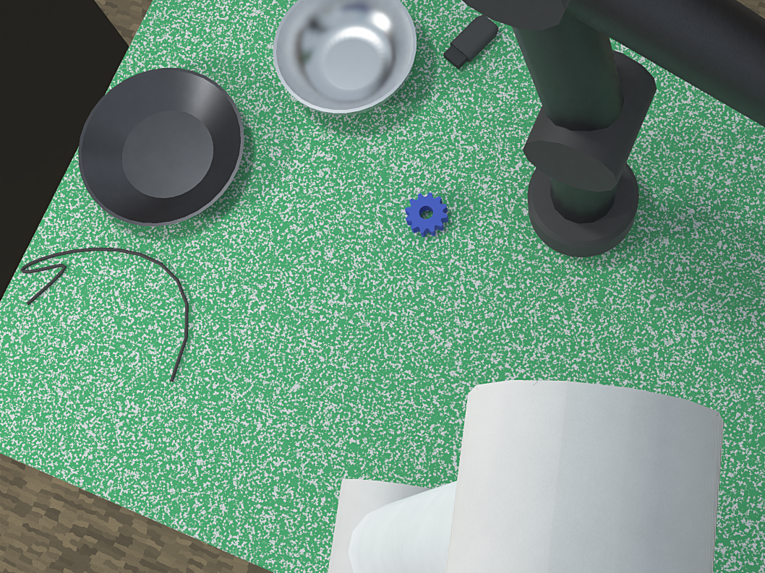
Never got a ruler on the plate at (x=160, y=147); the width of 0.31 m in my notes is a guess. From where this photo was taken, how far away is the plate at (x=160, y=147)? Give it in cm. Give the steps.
Physical size ≈ 15.1 cm
Edge pixels: (101, 207), (221, 87)
Size in pixels = √((221 − 101)² + (207 − 87)²) = 170 px
Focal length ≈ 1090 px
Distance from the camera = focal length × physical size / size in pixels = 1090 × 15.1 / 170 = 96.8 cm
